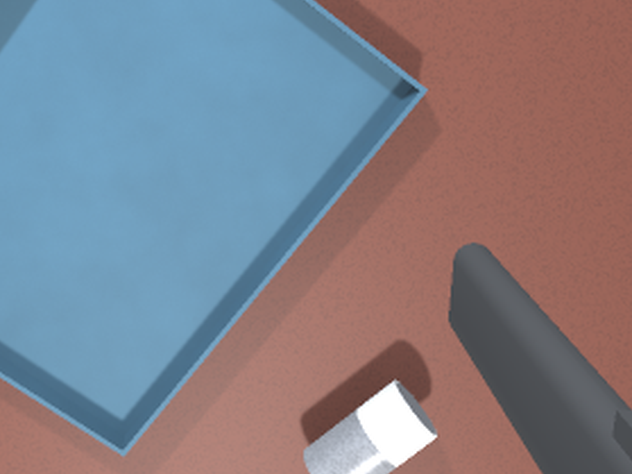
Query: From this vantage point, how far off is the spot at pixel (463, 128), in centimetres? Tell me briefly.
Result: Approximately 40.4 cm.
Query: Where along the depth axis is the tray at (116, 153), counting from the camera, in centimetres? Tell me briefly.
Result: 38 cm or so.
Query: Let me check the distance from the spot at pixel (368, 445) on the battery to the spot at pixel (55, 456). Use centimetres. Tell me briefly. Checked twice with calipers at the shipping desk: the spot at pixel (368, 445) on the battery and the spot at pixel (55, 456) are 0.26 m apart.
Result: I get 26 cm.
